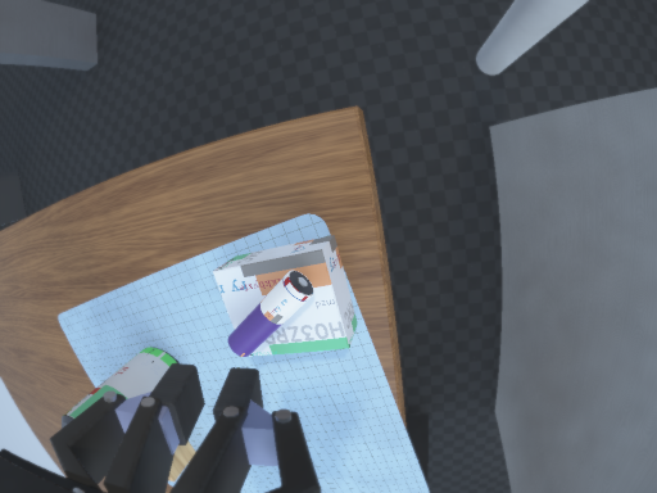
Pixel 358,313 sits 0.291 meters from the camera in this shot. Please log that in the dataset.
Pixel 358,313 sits 0.291 meters from the camera.
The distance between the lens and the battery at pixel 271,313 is 0.233 meters.
